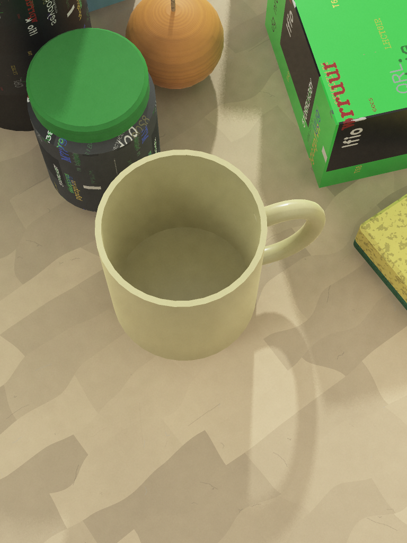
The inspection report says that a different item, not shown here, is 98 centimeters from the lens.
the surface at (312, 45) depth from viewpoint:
48.3 centimeters.
